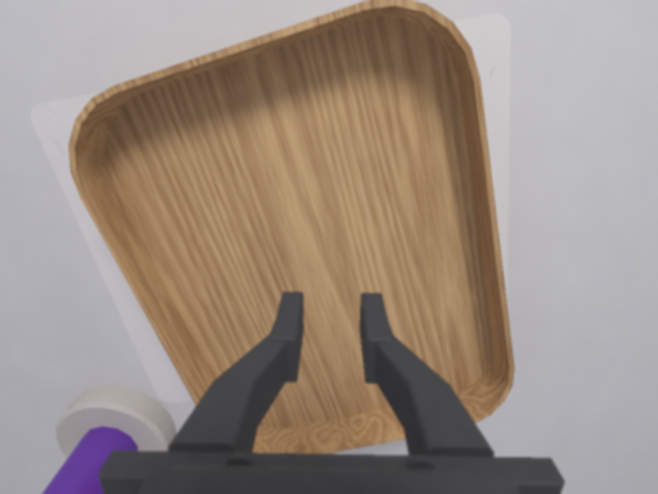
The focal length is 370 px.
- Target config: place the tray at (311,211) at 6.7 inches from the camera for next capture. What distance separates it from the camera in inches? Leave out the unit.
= 9.4
